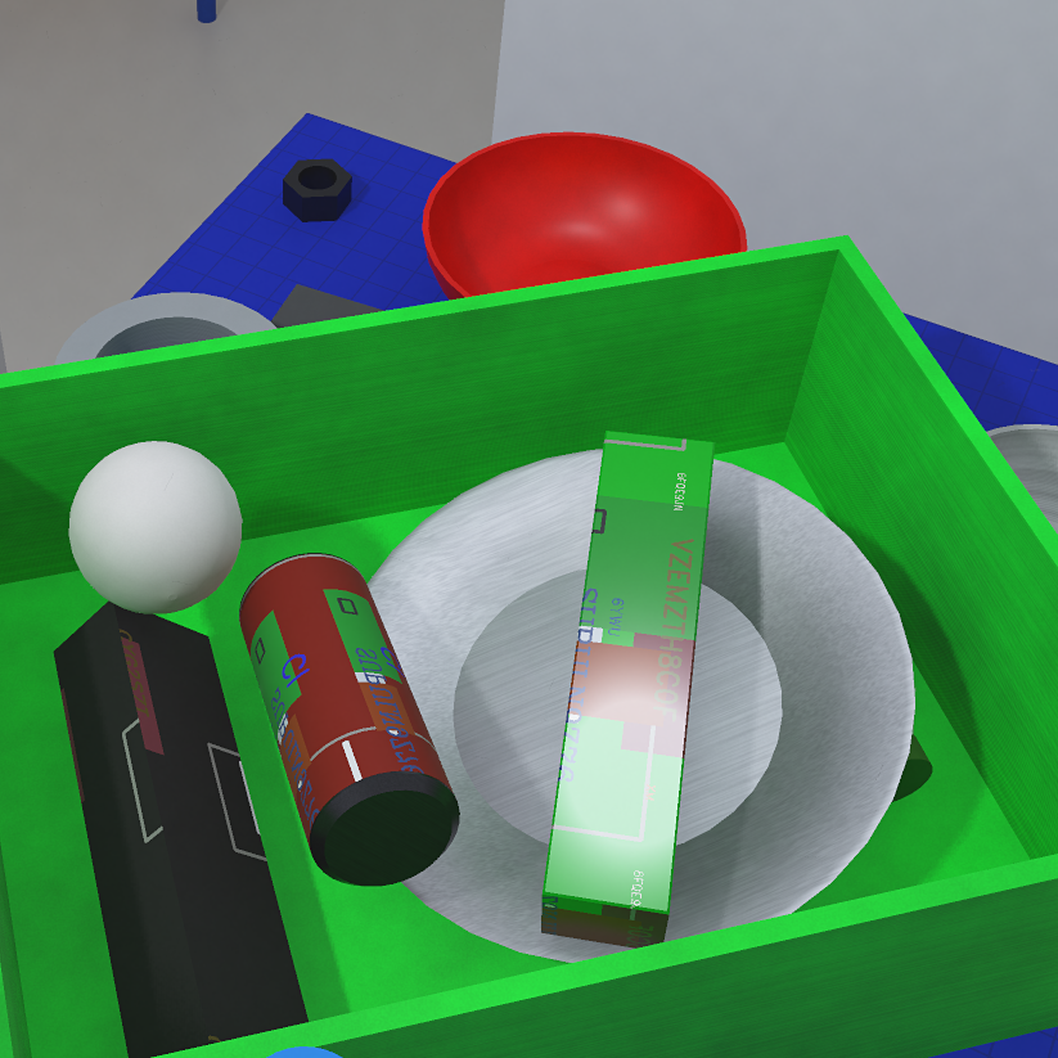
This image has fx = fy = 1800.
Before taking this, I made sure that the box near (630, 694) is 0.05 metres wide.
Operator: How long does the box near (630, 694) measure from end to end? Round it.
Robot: 0.23 metres.
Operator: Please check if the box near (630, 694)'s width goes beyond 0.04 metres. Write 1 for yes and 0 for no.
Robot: 1
